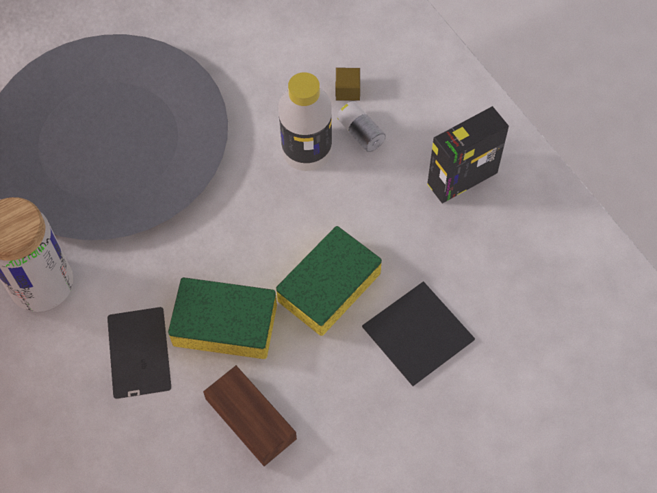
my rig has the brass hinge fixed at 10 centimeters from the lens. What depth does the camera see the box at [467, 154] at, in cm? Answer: 104
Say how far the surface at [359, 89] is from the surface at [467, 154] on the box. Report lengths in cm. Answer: 16
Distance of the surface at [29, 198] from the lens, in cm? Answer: 110
